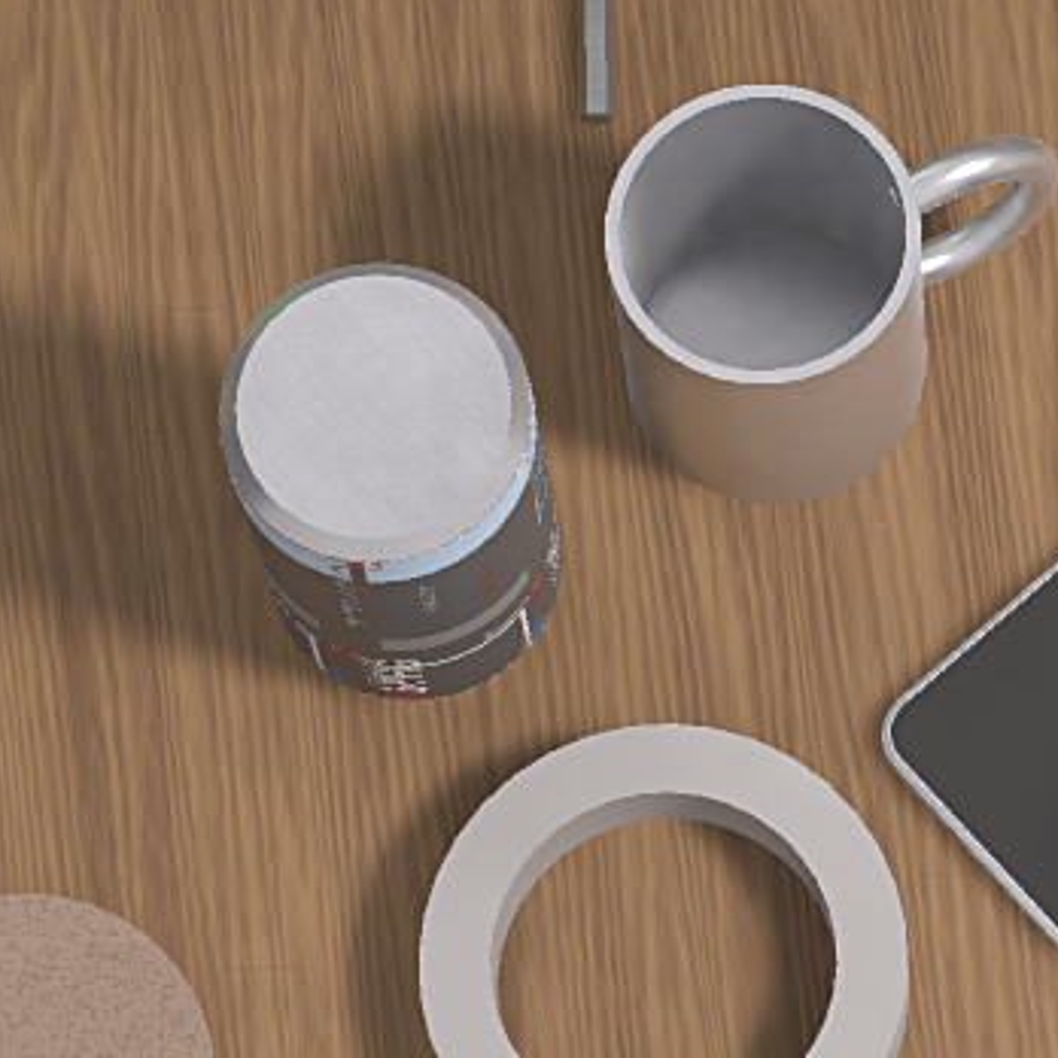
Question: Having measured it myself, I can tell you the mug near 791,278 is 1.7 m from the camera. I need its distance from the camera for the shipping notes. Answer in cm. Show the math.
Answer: Distance from the camera = 170.0 cm (from the question)
No estimate is needed, so the answer is 170.0 cm.
